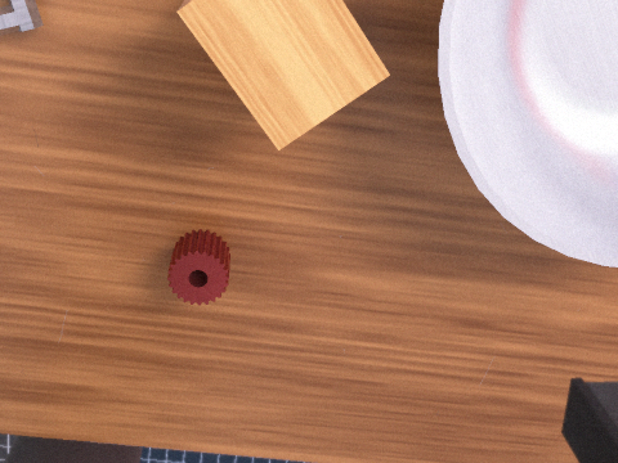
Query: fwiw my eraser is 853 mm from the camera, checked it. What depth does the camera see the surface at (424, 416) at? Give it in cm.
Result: 29.5 cm
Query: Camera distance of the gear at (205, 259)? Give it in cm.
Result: 24.2 cm
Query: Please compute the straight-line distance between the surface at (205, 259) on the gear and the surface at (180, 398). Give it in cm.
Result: 7.1 cm
